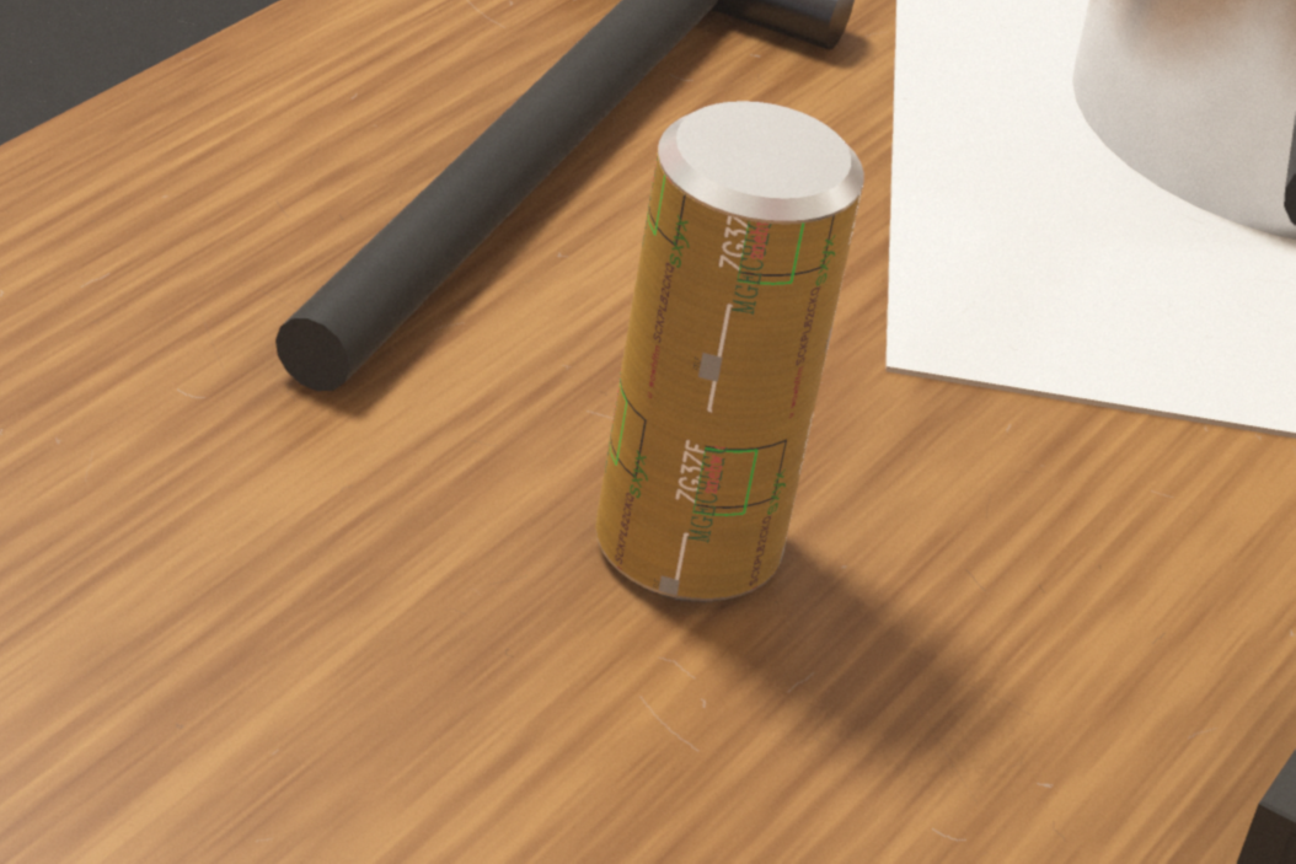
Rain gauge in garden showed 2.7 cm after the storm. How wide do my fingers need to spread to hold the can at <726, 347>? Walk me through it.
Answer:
Distance ~ 75.1 cm
Opposite edges: (627, 335), (823, 368)
Size in pixels = sqrt((823 - 627)**2 + (368 - 335)**2) = 199 px
Focal length ~ 2870 px
Physical size = distance * size in pixels / focal length = 75.1 * 199 / 2870 = 5.2 cm
